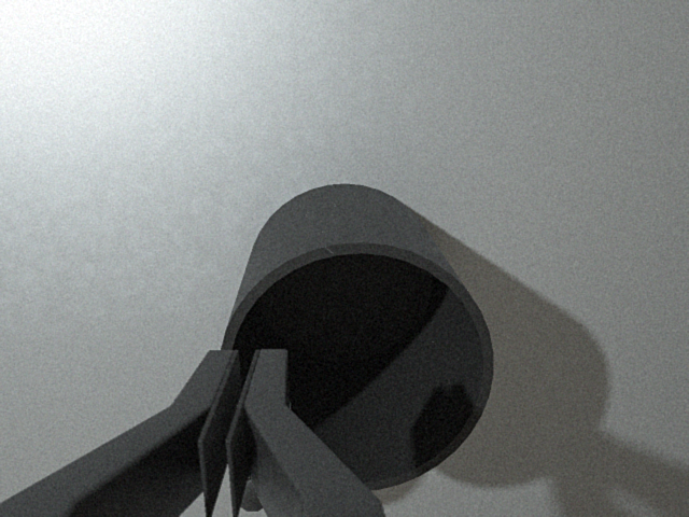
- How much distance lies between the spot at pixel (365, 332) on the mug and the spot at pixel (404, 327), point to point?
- around 0.6 inches
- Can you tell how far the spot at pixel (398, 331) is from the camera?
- around 10.4 inches
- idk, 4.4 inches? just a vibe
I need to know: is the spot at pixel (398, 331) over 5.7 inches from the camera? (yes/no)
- yes
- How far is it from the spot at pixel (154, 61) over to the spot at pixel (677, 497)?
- around 11.8 inches
